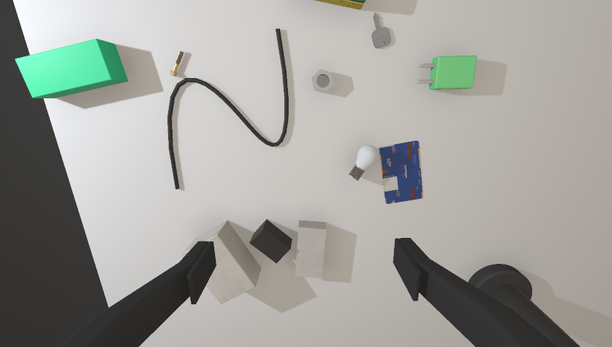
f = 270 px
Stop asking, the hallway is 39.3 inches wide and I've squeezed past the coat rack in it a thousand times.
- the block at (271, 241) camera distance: 15 inches
